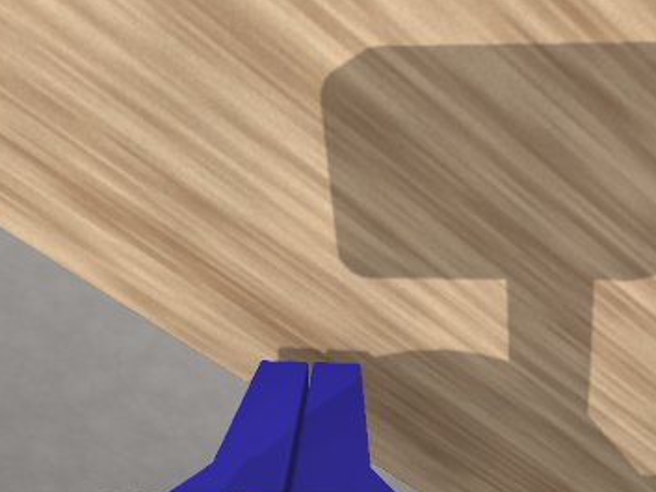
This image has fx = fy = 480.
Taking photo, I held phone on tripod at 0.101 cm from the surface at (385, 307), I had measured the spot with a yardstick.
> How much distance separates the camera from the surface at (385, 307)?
I think there's been a mix-up: it looks like 0.101 m, not 0.101 cm.
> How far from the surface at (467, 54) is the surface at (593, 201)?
Roughly 0.037 m.
